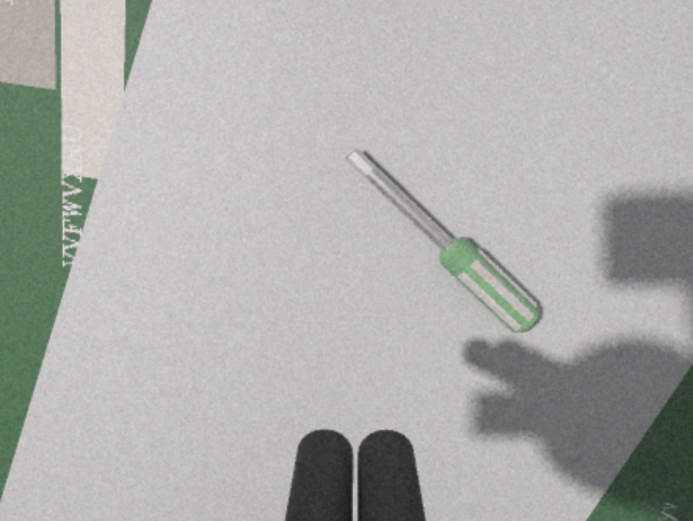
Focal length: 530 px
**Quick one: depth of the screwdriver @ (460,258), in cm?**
20.2 cm

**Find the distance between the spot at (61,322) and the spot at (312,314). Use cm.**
10.9 cm

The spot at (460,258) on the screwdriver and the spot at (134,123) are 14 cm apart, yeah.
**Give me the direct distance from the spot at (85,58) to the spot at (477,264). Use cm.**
17.3 cm

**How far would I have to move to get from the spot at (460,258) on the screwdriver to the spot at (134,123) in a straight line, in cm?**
14 cm

